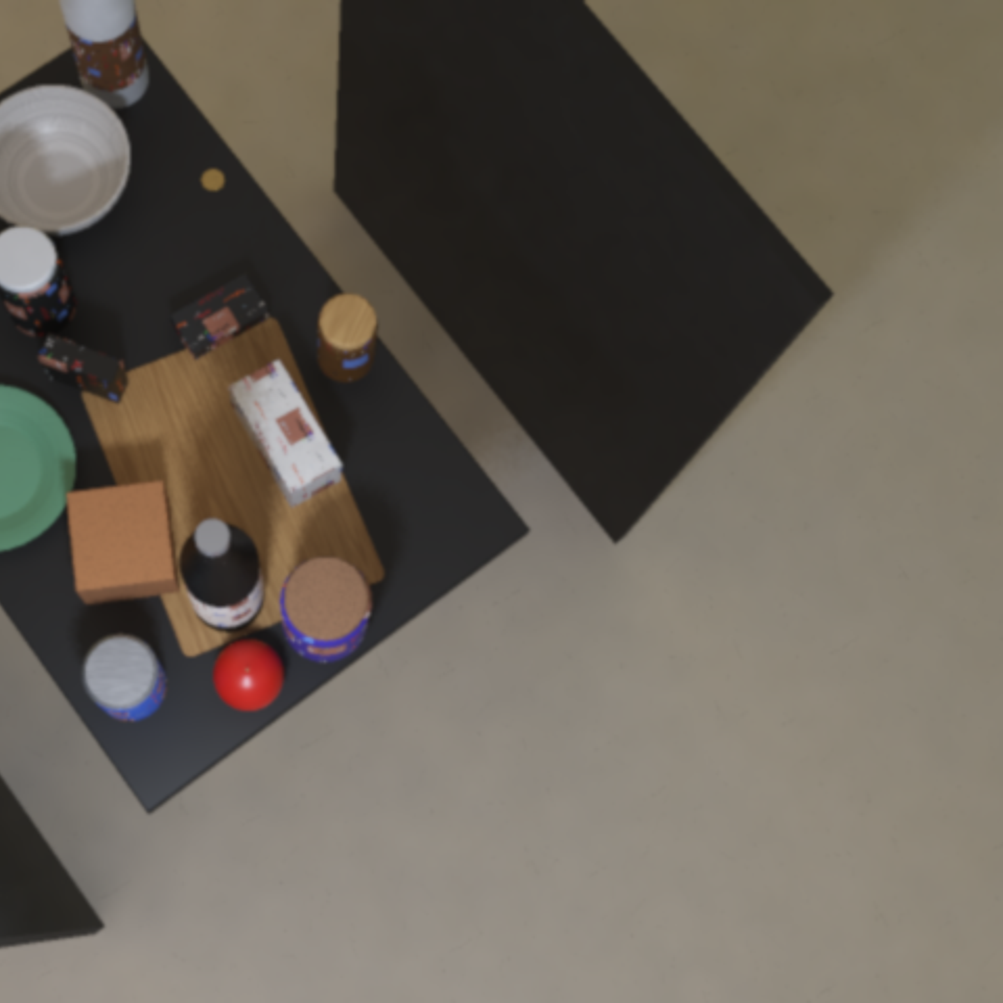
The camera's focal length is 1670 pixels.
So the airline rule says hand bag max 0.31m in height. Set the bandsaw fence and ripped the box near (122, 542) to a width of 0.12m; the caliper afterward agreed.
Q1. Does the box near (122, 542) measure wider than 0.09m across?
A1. yes

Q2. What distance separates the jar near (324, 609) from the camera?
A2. The camera is separated from the jar near (324, 609) by 1.88m.

